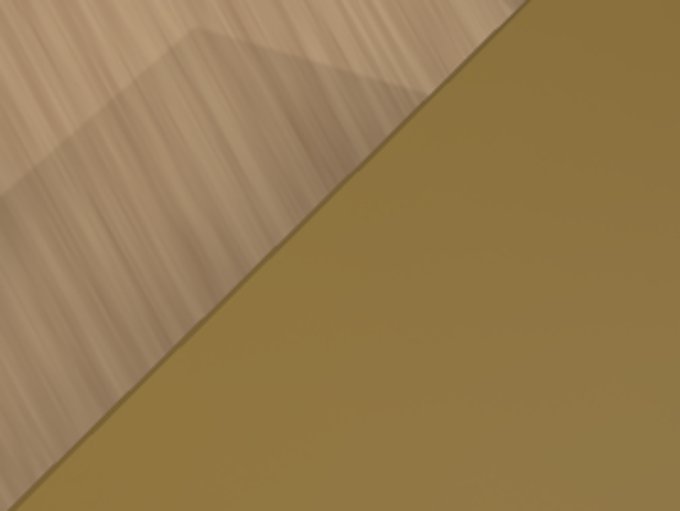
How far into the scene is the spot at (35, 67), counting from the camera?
It's roughly 0.261 meters from the lens.

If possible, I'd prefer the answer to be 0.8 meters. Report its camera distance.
That's 0.261 meters.

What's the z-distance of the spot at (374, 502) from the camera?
Approximately 0.157 meters.

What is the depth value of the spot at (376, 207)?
Roughly 0.169 meters.

